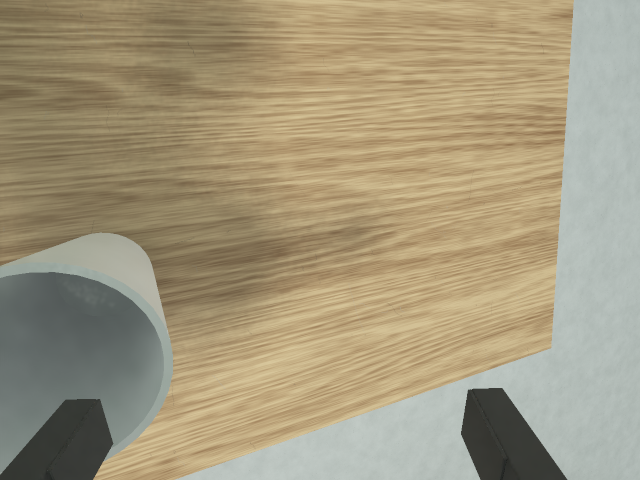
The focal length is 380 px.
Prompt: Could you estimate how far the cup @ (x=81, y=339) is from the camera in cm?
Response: 19.9 centimetres

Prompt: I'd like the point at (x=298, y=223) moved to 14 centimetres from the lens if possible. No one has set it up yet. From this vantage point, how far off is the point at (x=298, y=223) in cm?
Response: 26.1 centimetres

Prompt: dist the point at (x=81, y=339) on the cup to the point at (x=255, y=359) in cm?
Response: 11.1 centimetres

